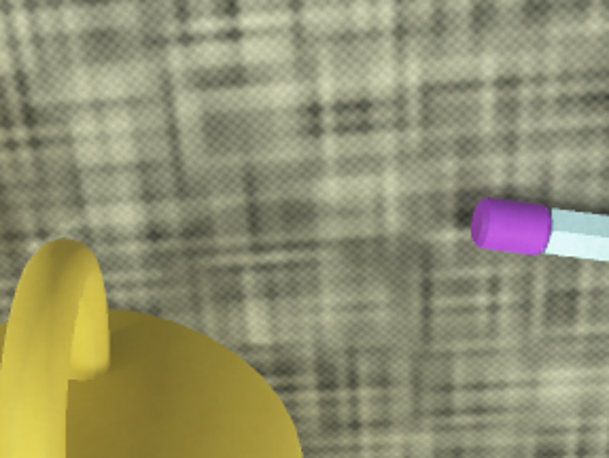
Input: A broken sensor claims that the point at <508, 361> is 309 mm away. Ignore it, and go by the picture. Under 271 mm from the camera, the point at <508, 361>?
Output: Yep
